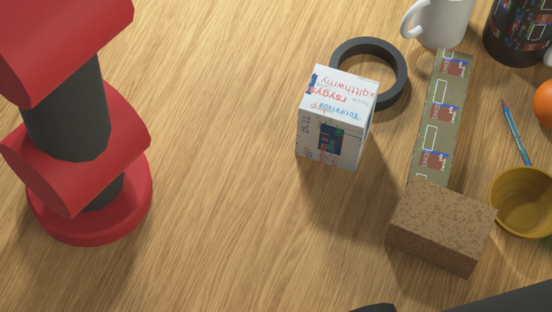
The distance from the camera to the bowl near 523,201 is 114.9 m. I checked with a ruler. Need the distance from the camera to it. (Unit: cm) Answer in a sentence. I think there's been a mix-up: it looks like 114.9 cm, not 114.9 m.
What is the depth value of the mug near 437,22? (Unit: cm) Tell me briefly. About 120 cm.
